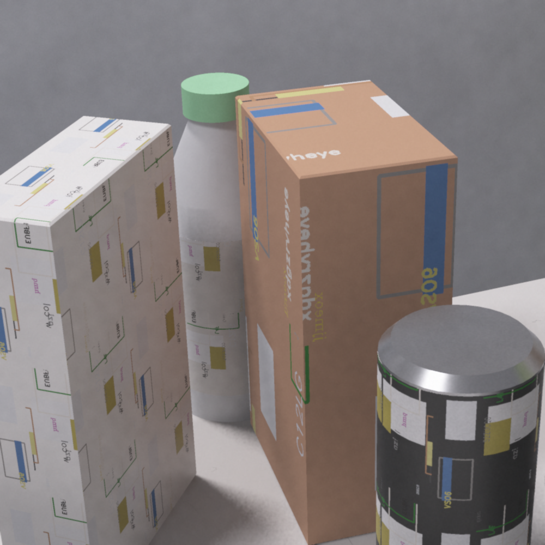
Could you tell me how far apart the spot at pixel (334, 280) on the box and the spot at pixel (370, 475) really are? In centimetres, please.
Roughly 9.3 centimeters.

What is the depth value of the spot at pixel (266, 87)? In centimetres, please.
It's 98.9 centimeters away.

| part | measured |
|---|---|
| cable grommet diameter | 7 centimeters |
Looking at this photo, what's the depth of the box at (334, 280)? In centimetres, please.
The box at (334, 280) sits about 45.9 centimeters away.

